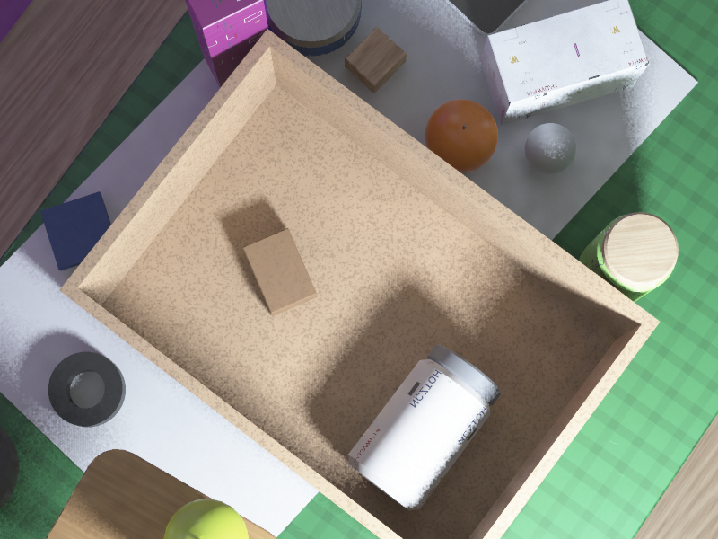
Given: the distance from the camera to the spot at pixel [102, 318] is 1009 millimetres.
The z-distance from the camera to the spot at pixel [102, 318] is 1009 millimetres.
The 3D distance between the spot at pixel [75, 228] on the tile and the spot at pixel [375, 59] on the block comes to 241 millimetres.
